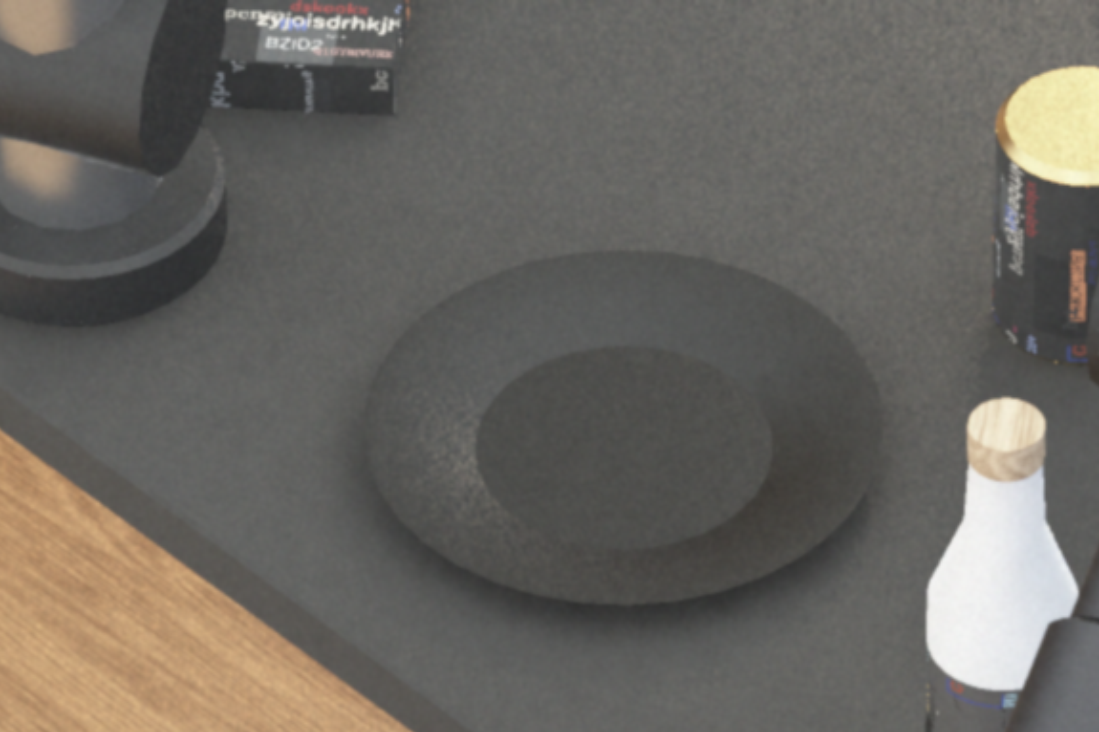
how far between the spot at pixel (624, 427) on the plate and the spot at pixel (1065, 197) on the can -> 0.21 meters.
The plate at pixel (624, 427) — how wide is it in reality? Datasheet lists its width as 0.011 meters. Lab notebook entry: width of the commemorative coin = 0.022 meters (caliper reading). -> It looks closer to 0.22 meters, so I'd double-check that 0.011 meters.
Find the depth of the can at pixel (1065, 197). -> 4.79 meters.
